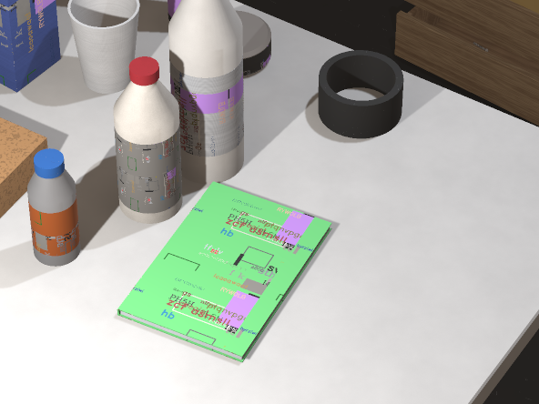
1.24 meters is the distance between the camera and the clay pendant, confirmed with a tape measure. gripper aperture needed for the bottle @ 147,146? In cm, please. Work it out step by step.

Distance from the camera ≈ 213.4 cm
Opposite edges: (114, 141), (180, 138)
Size in the image = √((180 - 114)² + (141 - 138)²) = 66 px
Focal length ≈ 2100 px
Physical size = distance from the camera · size in the image / focal length = 213.4 · 66 / 2100 = 6.7 cm
